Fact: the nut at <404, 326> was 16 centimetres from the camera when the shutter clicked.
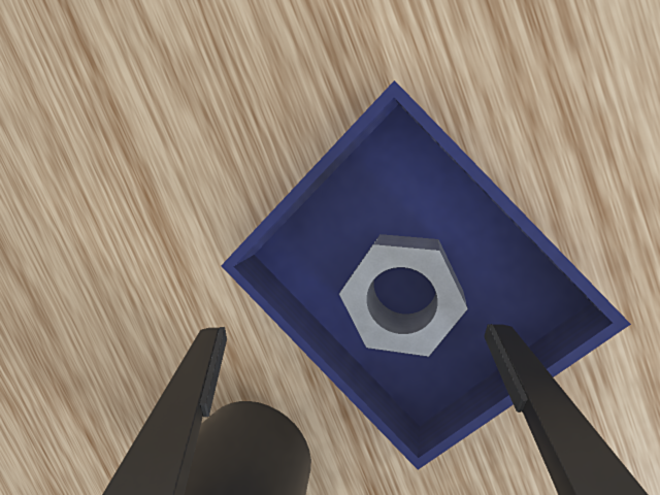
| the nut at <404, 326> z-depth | 16 centimetres |
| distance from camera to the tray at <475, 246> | 16 centimetres |
